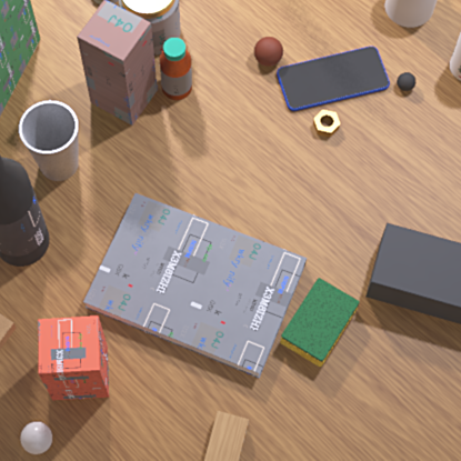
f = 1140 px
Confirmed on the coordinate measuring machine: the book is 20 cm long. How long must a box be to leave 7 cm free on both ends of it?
34 cm
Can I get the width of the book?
14 cm
